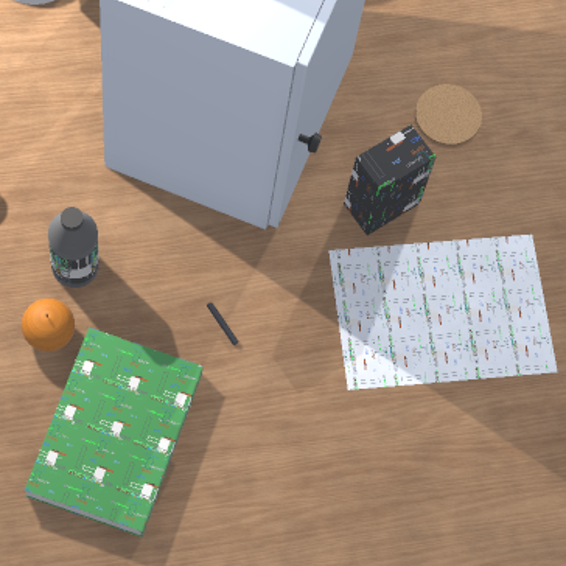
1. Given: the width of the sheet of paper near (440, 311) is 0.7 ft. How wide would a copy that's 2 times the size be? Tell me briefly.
That comes to 1.4 ft.
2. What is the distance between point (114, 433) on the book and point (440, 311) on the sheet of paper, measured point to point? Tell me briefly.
1.7 ft
